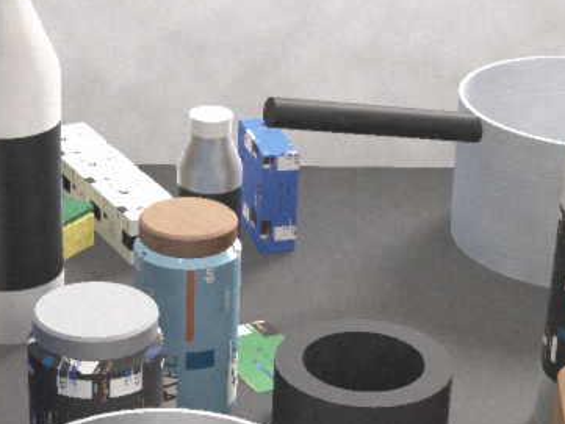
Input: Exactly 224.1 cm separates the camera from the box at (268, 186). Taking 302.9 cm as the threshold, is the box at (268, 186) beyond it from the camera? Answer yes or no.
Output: No
